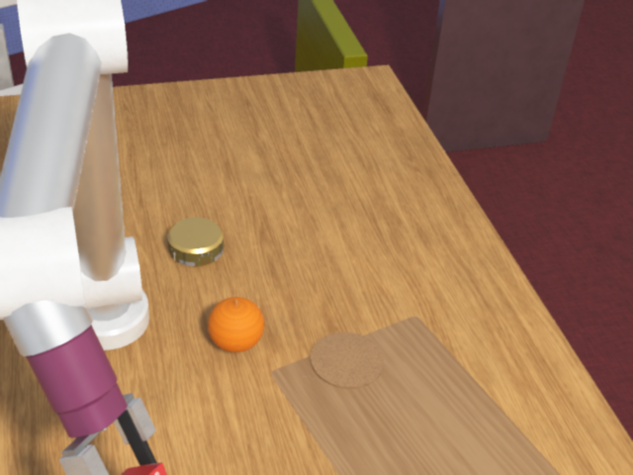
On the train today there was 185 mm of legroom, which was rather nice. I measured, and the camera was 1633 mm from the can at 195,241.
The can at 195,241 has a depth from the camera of 1633 mm.
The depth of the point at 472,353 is 1517 mm.
